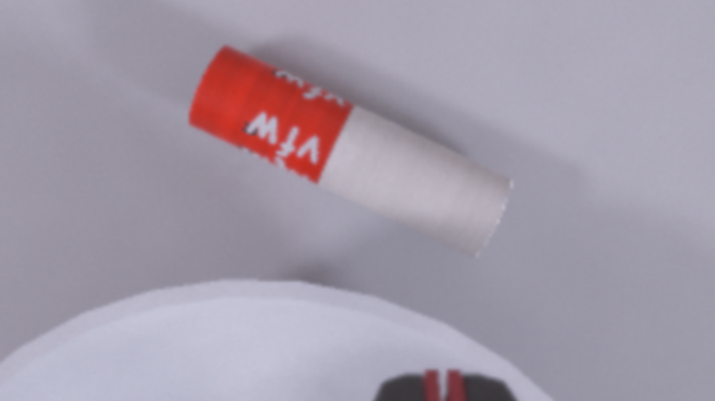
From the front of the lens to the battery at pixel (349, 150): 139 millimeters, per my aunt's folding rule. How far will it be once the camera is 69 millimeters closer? 70 millimeters
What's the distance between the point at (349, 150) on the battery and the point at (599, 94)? About 49 millimeters
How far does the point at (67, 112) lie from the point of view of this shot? About 156 millimeters
